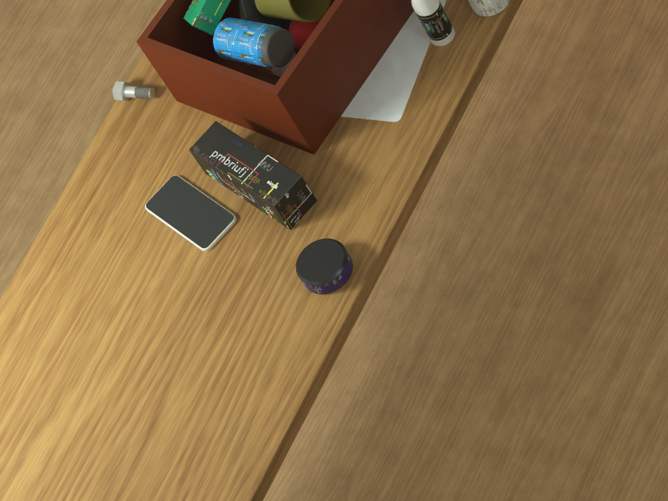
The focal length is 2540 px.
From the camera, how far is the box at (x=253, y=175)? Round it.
402 cm
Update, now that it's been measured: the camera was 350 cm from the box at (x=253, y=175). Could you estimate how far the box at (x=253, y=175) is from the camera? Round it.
350 cm
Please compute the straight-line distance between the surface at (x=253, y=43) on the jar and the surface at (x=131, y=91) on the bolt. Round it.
30 cm
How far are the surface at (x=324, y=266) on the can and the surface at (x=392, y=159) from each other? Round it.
20 cm
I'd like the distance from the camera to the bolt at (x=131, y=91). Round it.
372 cm
